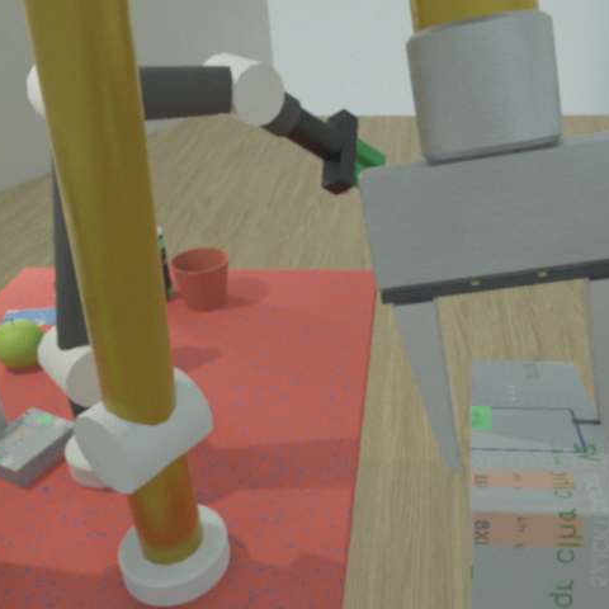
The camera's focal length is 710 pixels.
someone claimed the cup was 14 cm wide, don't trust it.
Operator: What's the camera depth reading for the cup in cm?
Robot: 111.6 cm.
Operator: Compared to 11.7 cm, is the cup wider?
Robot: No.
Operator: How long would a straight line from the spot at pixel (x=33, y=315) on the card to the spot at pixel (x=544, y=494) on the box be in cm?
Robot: 105.9 cm.
